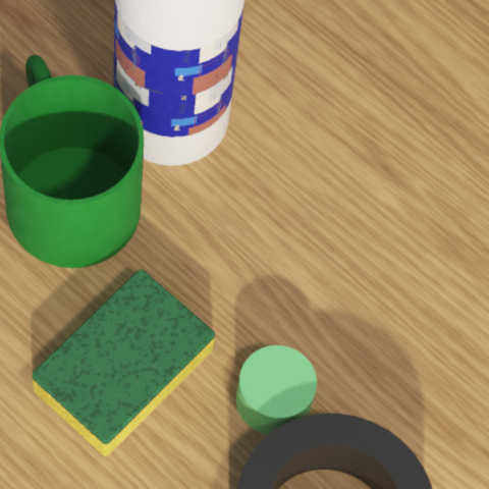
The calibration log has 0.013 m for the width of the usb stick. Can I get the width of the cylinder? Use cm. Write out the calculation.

Depth ≈ 117.0 cm
Opposite edges: (236, 405), (313, 367)
Apparent span = √((313 - 236)² + (405 - 367)²) = 86 px
Focal length ≈ 1950 px
Physical span = depth · apparent span / focal length = 117.0 · 86 / 1950 = 5.2 cm
